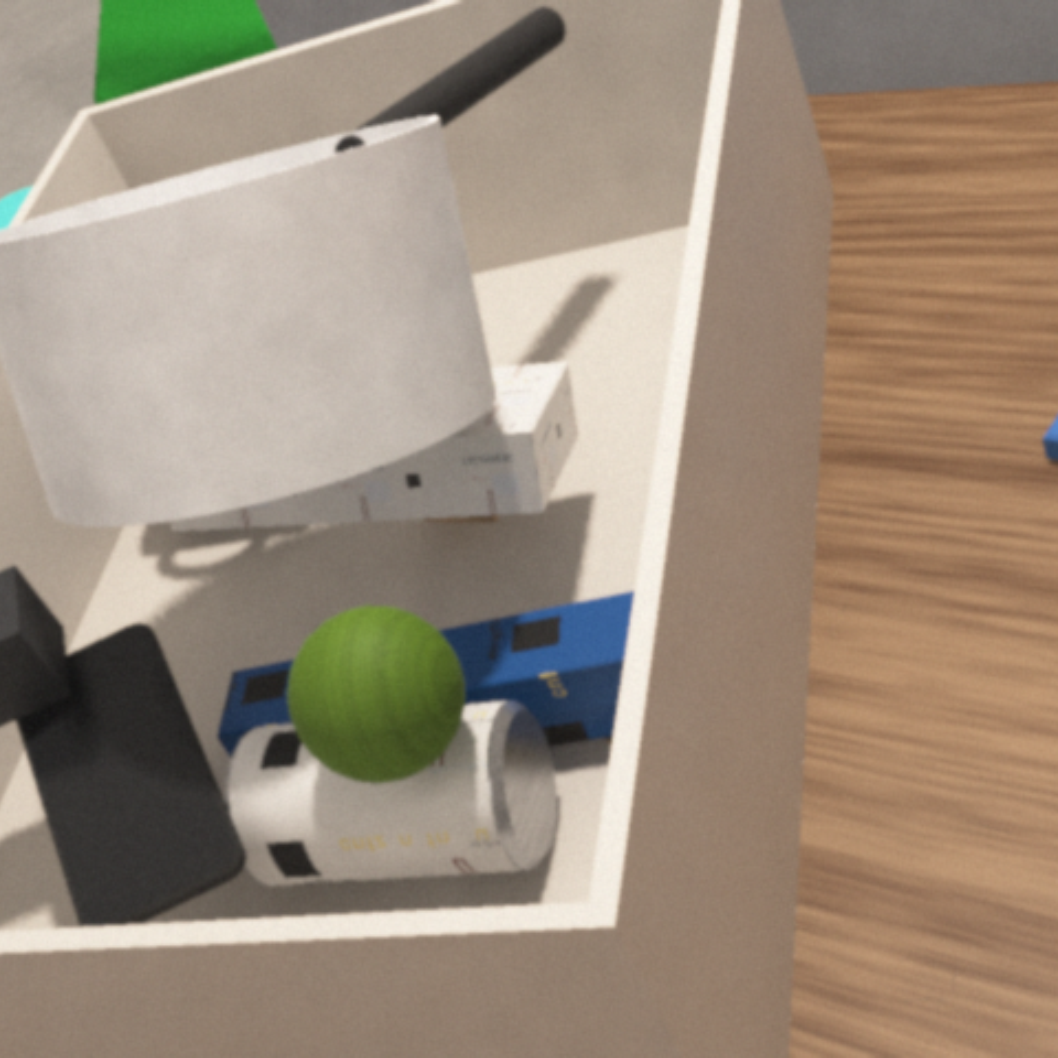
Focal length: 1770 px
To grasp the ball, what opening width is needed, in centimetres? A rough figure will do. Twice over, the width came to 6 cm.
6 cm.

